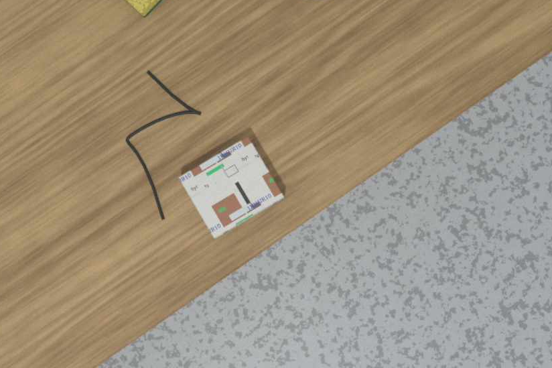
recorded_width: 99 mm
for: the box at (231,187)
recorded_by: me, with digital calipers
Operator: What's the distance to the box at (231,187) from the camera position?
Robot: 1212 mm
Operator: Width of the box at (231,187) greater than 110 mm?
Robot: nope
